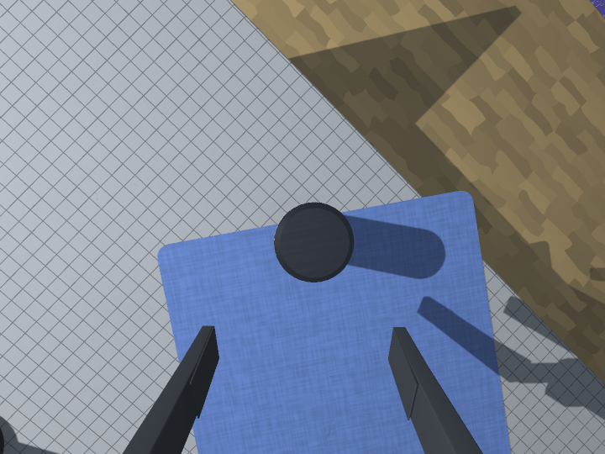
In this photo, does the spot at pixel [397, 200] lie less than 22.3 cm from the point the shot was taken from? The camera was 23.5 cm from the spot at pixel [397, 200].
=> No
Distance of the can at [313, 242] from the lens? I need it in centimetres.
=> 13.2 cm.
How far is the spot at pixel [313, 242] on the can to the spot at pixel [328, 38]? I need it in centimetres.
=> I get 97.1 cm.
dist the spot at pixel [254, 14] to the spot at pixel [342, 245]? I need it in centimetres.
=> Straight line: 100.8 cm.
